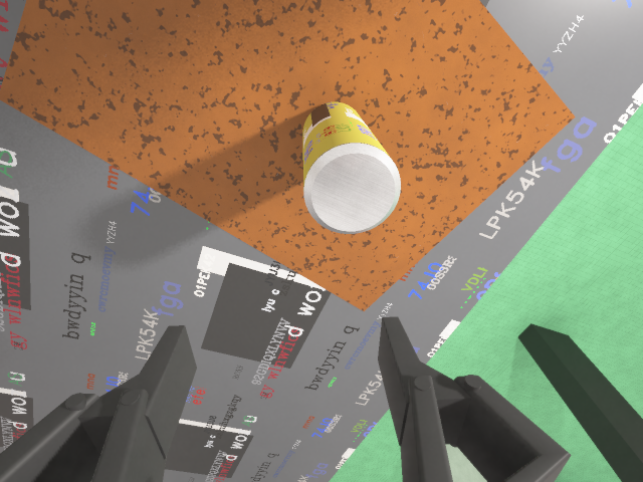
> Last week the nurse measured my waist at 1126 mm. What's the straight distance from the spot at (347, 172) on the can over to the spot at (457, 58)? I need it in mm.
174
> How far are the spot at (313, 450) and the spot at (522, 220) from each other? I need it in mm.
480
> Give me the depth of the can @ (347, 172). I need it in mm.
174
